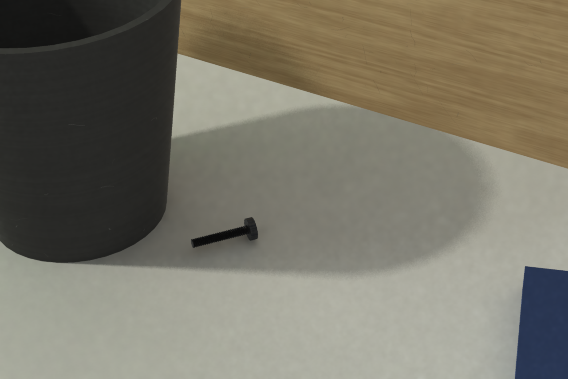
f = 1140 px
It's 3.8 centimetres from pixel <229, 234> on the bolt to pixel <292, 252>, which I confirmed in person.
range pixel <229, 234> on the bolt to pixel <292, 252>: 3.8 centimetres
